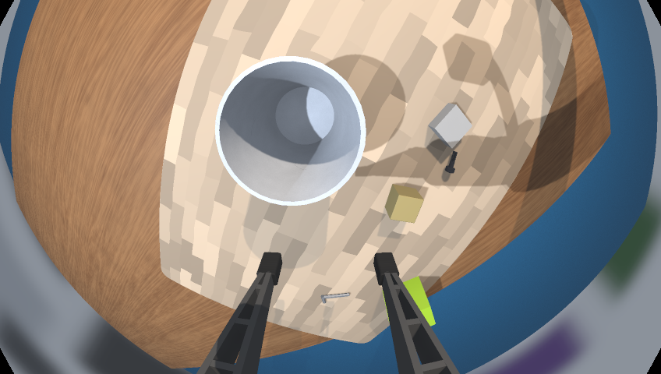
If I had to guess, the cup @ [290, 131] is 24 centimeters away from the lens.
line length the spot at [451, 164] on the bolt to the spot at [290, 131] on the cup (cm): 18
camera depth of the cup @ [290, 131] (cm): 22
